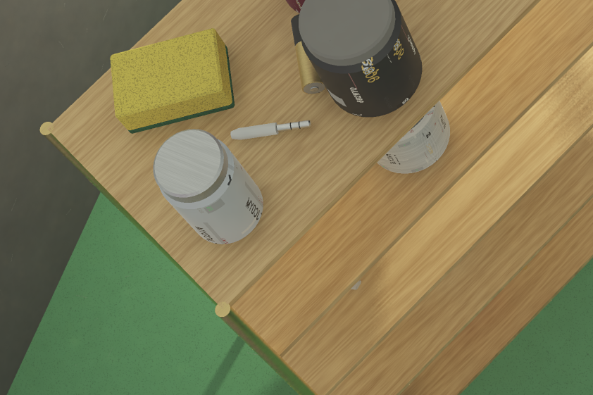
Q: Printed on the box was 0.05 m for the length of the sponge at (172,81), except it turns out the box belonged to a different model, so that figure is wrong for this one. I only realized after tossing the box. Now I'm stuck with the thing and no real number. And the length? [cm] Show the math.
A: Depth: about 133.5 cm
Endpoints: (114, 95), (229, 66)
Size in the image = sqrt((229 - 114)^2 + (95 - 66)^2) = 119 px
Focal length: about 1540 px
True size = depth * size in the image / focal length = 133.5 * 119 / 1540 = 10.3 cm
